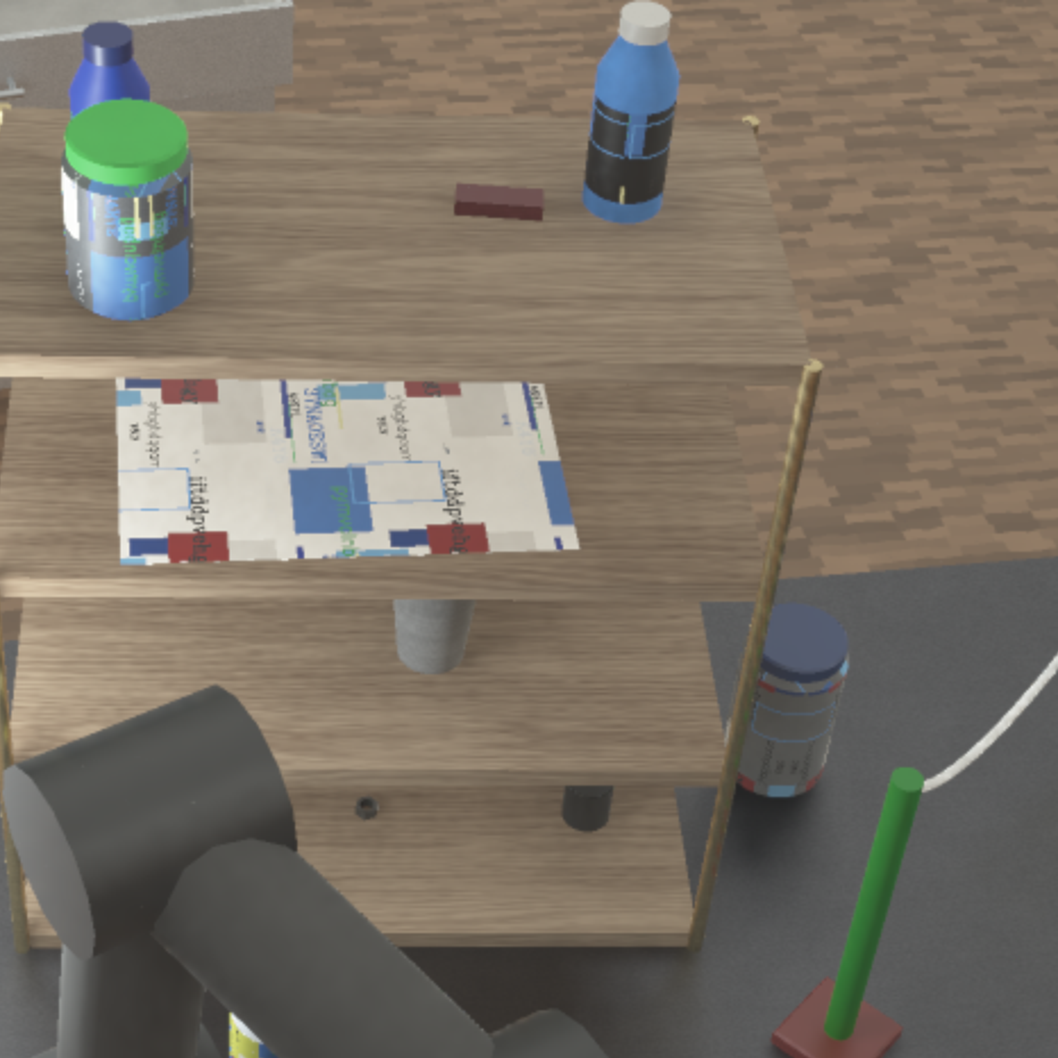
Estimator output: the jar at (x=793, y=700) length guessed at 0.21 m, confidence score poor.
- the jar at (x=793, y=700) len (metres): 0.16
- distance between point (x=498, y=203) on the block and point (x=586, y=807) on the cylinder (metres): 0.53
